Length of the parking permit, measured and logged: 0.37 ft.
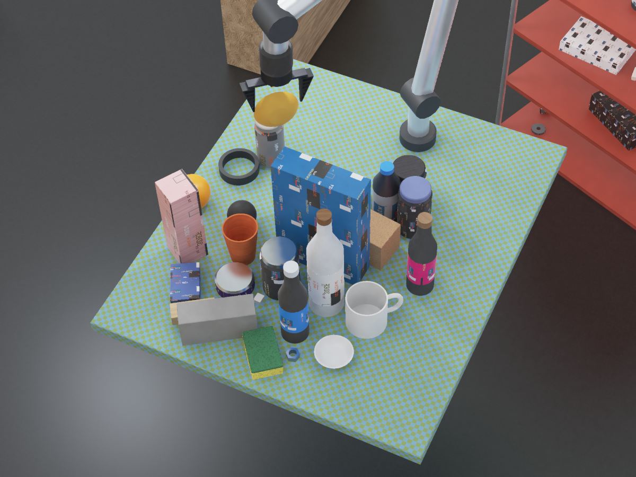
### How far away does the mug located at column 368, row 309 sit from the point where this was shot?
8.7 ft

